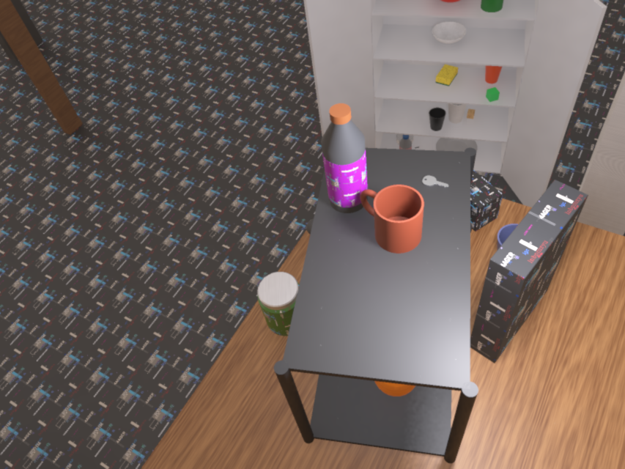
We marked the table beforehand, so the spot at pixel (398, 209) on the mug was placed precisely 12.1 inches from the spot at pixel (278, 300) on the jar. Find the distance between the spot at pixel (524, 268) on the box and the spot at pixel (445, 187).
Roughly 7.3 inches
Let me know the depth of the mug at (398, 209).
Roughly 33.3 inches
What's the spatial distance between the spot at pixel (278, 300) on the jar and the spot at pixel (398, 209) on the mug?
12.1 inches
